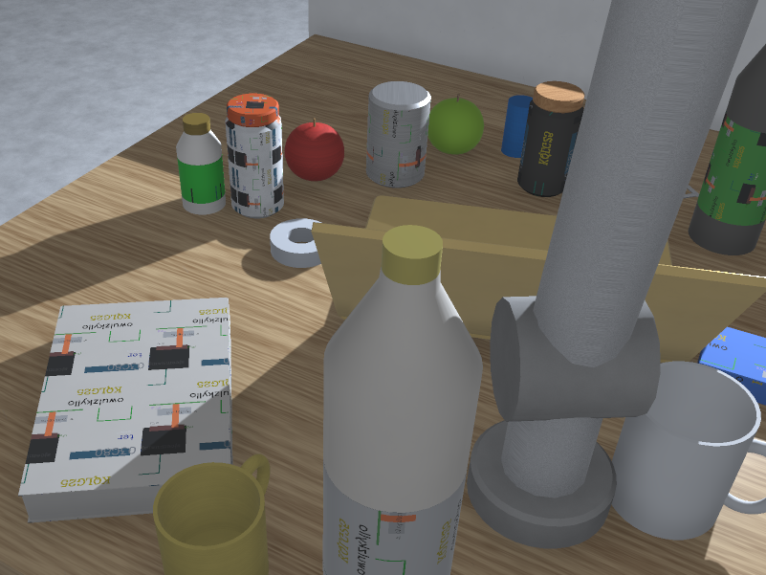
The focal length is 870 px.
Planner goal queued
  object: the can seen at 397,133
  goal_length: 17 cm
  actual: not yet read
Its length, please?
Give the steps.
Distance from the camera ≈ 105.8 cm
Opposite edges: (396, 187), (400, 82)
Apparent size = √((400 − 396)² + (187 − 82)²) = 105 px
Physical size = distance from the camera × apparent size ÷ focal length = 105.8 × 105 ÷ 870 = 12.8 cm
